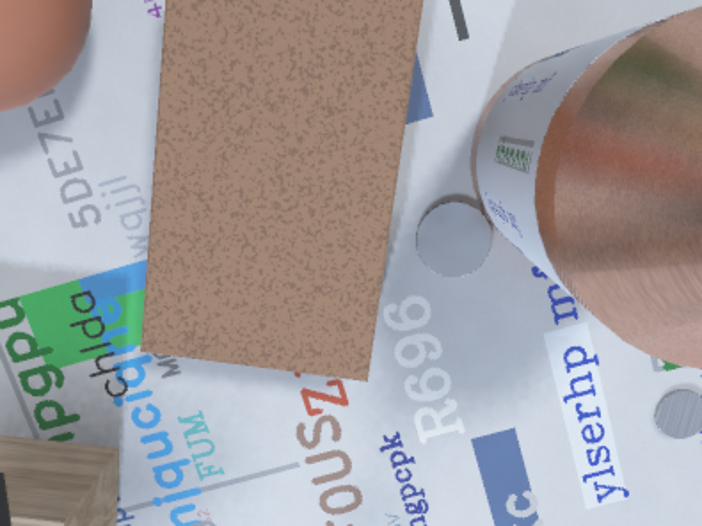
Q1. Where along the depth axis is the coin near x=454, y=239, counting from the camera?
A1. 0.249 m

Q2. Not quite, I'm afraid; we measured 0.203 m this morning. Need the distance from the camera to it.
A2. 0.203 m

